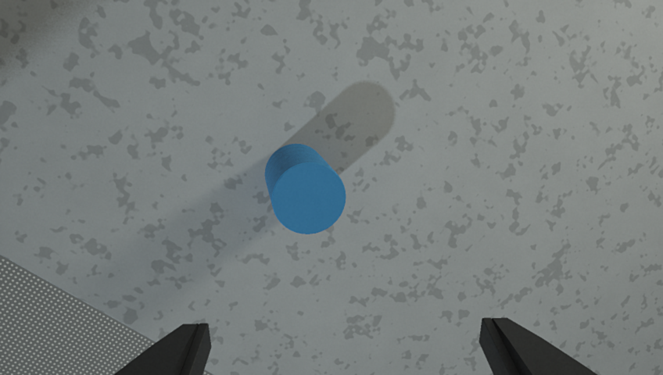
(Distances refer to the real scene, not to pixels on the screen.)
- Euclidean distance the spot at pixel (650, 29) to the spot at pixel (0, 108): 448 millimetres
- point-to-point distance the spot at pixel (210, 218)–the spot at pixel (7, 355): 1164 millimetres
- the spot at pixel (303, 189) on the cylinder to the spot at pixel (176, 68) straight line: 116 millimetres
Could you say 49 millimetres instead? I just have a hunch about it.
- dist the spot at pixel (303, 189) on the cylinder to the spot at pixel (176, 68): 116 millimetres
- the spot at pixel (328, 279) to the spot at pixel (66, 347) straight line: 1111 millimetres
